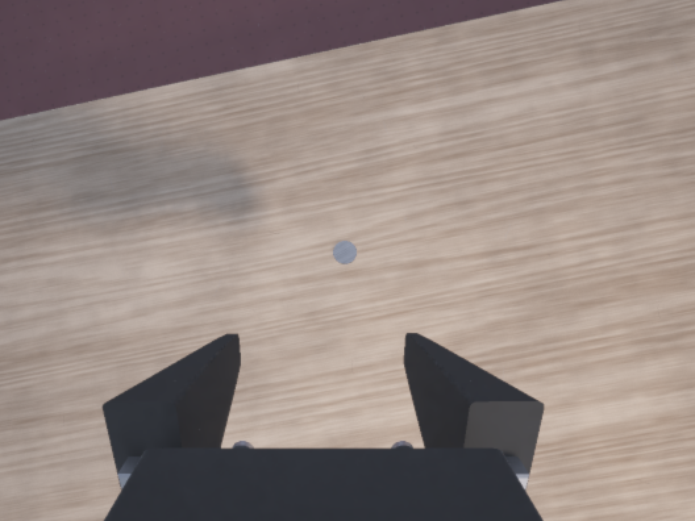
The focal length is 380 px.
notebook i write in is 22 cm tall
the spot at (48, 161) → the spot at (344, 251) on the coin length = 29 cm.
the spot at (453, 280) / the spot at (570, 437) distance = 15 cm.
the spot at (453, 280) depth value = 33 cm.
